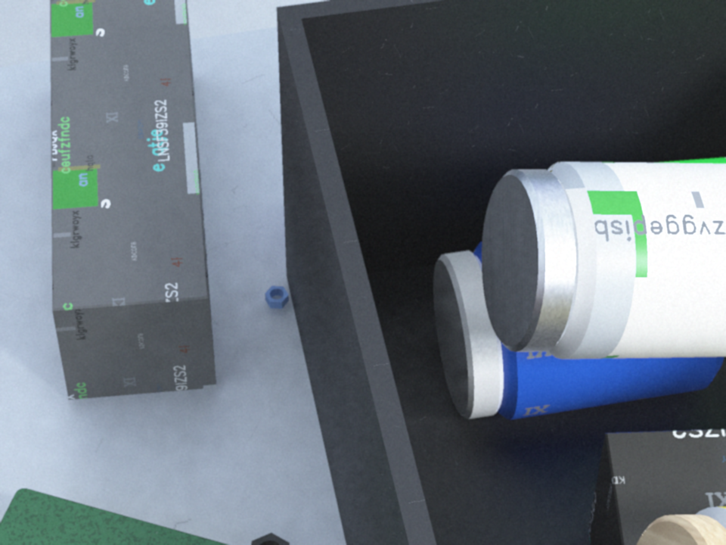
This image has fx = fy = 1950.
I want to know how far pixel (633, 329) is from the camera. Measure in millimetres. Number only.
700
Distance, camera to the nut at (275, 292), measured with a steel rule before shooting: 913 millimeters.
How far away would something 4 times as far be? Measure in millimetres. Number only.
3652
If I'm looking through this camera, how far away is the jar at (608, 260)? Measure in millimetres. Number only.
687
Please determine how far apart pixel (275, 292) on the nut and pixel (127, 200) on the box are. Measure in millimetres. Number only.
90
